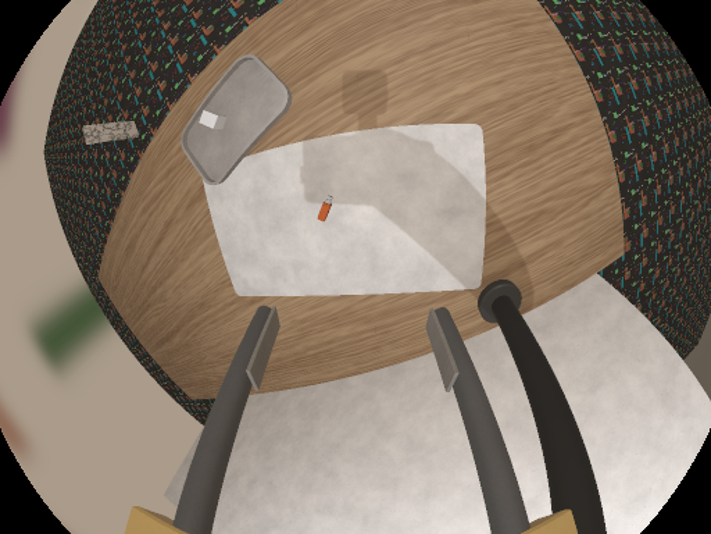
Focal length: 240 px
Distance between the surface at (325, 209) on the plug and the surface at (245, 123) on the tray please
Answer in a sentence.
A string stretched from the surface at (325, 209) on the plug to the surface at (245, 123) on the tray would measure 22.1cm.

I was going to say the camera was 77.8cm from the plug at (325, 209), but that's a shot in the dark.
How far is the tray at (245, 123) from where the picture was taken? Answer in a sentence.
The depth at the tray at (245, 123) is 34.6cm.

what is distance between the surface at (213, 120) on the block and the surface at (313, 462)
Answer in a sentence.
The direct distance between the surface at (213, 120) on the block and the surface at (313, 462) works out to 82.6cm.

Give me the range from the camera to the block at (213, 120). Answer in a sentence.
The distance from the camera to the block at (213, 120) is 32.3cm.

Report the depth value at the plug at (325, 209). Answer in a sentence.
The plug at (325, 209) is at a depth of 38.5cm.

